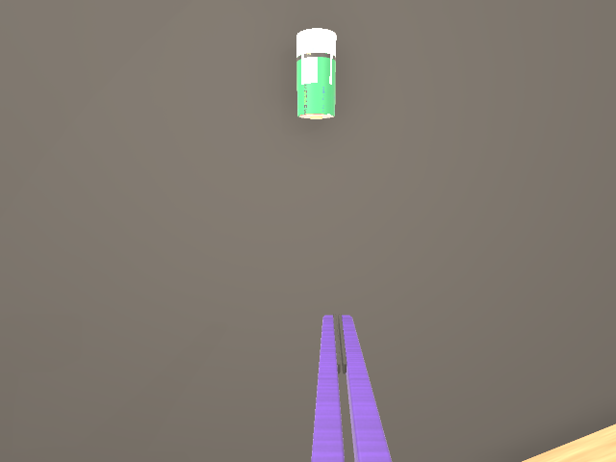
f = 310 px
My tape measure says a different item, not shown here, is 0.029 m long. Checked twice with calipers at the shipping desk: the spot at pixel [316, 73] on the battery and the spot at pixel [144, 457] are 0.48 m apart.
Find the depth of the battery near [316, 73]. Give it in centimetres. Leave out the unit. 25.2
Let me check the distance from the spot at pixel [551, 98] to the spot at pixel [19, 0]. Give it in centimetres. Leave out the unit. 48.3
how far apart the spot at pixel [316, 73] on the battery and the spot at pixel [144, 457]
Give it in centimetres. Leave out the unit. 48
